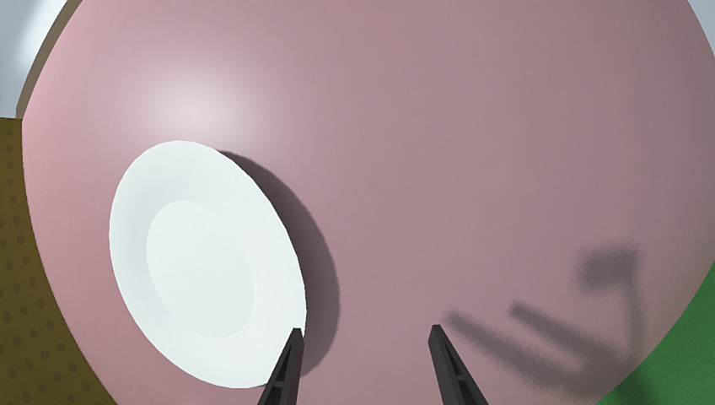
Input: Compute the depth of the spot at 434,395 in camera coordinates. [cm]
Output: 18.8
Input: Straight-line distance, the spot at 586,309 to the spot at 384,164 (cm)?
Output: 23.5
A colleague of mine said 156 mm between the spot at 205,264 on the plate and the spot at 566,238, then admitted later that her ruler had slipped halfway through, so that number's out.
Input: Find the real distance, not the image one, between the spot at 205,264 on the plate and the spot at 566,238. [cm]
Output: 29.8
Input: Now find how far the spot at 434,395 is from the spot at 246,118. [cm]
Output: 28.5
